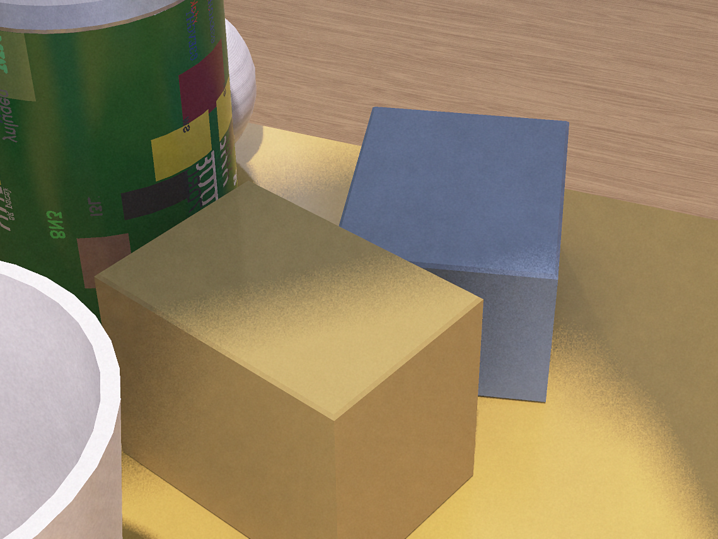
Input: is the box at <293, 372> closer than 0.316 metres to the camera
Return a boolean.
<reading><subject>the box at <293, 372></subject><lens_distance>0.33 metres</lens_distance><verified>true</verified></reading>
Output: false
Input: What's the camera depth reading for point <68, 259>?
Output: around 0.401 metres
